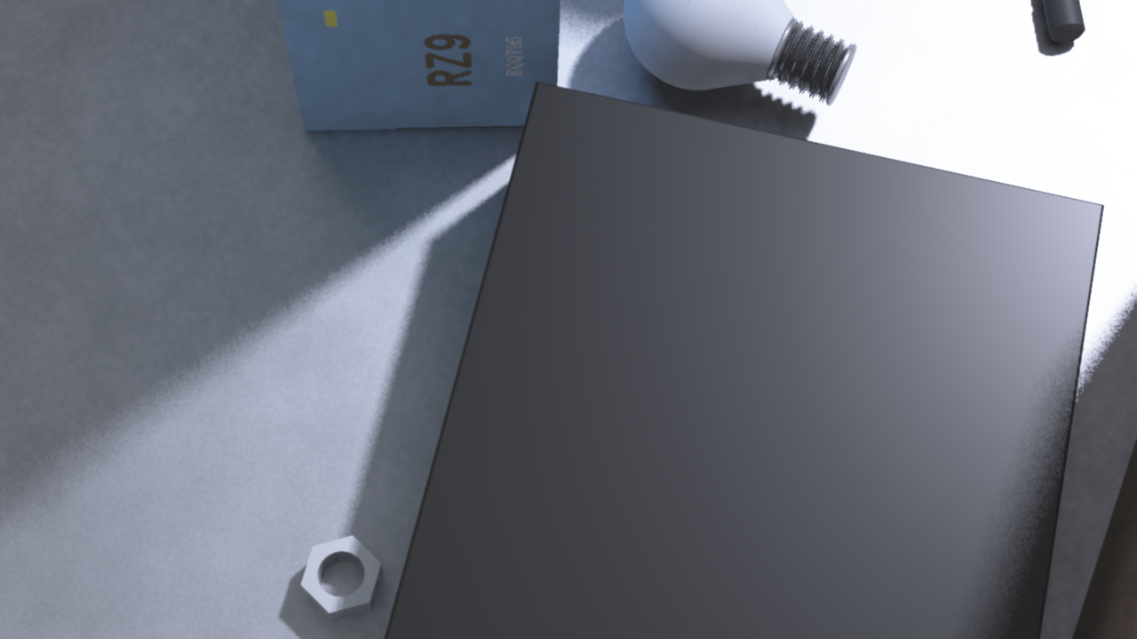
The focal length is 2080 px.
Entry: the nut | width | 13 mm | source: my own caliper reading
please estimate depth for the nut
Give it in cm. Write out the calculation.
Physical size ≈ 1.3 cm (your figure)
Endpoints: (303, 589), (382, 568)
Size in pixels = √((382 - 303)² + (589 - 568)²) = 82 px
Depth = focal length · physical size / size in pixels = 2080 · 1.3 / 82 = 33.0 cm
